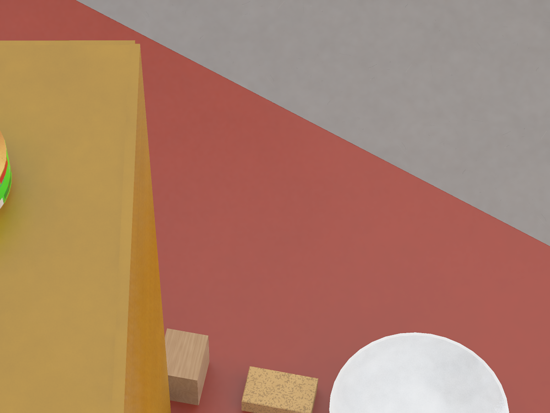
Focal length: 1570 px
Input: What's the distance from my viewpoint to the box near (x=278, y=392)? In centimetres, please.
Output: 153.1
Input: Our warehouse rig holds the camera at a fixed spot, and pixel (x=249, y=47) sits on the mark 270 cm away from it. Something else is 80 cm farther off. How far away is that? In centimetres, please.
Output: 350
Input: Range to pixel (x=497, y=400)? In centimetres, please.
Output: 151.2
